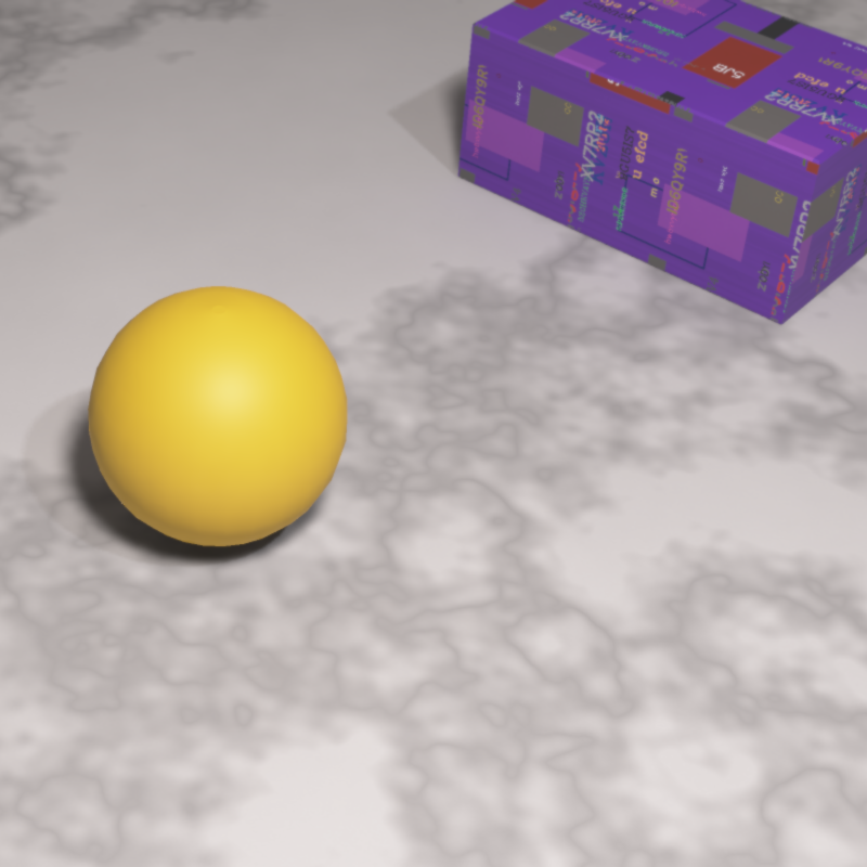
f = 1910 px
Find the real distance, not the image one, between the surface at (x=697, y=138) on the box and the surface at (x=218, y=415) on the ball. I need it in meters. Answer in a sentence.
The 3D distance between the surface at (x=697, y=138) on the box and the surface at (x=218, y=415) on the ball comes to 0.201 m.

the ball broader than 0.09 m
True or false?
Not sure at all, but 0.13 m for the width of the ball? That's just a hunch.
false

